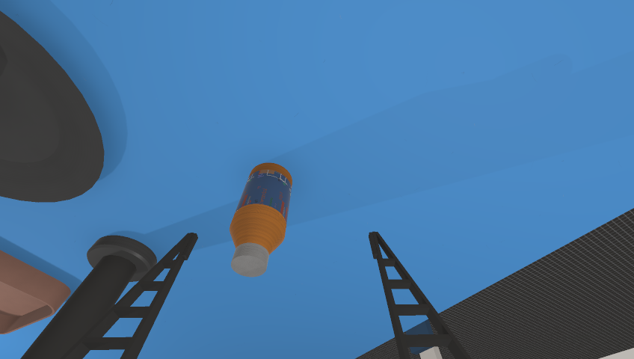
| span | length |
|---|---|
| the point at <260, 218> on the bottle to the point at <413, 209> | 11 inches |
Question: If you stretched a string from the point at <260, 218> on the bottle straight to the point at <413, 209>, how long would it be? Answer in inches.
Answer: 11

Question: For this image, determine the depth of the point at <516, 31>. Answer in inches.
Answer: 11.5

